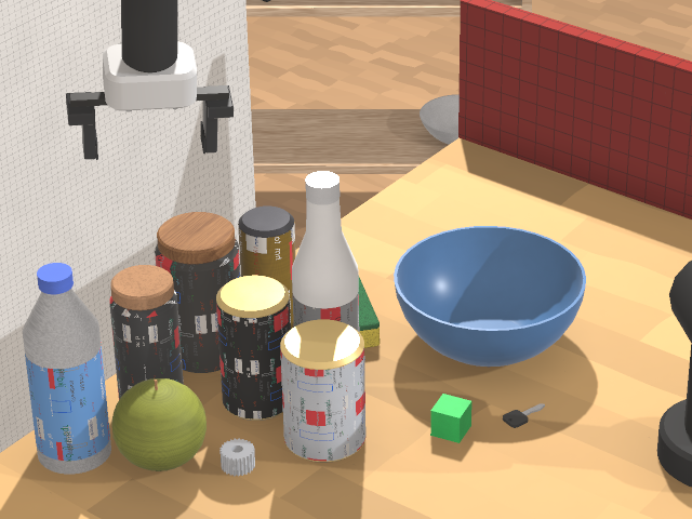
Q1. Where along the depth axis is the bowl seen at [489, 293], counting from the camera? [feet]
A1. Roughly 6.7 ft.

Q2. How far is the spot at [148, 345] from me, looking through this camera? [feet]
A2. It's roughly 6 ft from the lens.

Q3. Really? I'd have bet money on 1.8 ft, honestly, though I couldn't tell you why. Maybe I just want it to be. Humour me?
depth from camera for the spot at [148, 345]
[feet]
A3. About 6 ft from the camera.

